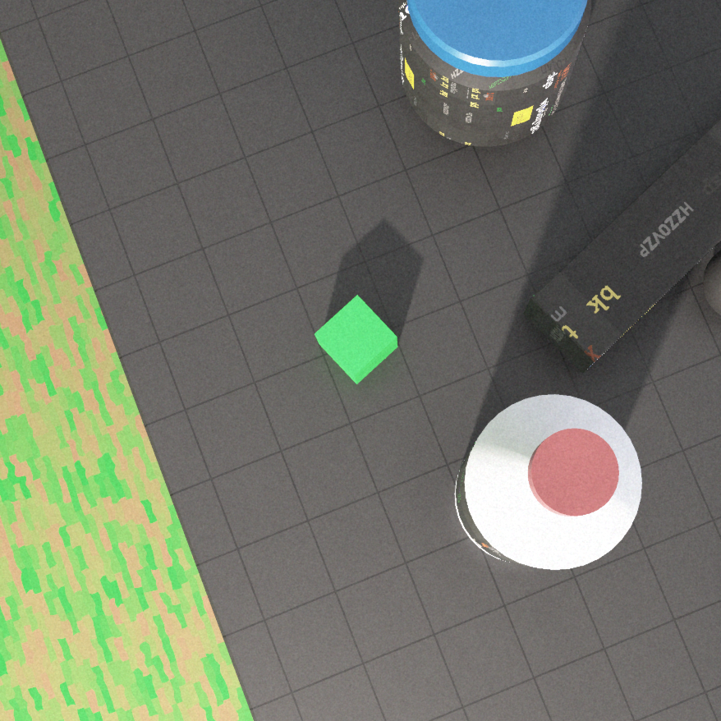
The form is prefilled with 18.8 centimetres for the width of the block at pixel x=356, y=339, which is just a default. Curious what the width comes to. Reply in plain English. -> Measured across, the block at pixel x=356, y=339 comes to 3 centimetres.
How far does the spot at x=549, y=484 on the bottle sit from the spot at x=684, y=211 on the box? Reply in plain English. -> A string stretched from the spot at x=684, y=211 on the box to the spot at x=549, y=484 on the bottle would measure 22.2 centimetres.
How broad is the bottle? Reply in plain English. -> In reality, the bottle is 6.9 centimetres wide.
